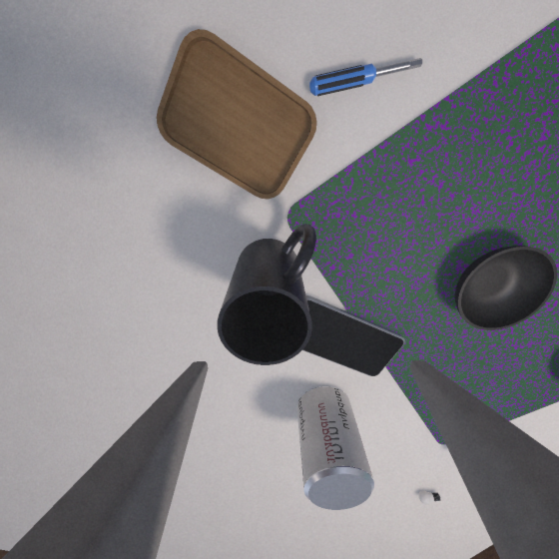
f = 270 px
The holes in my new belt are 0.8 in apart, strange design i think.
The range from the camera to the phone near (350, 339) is 12.5 in.
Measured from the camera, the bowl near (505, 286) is 11.7 in away.
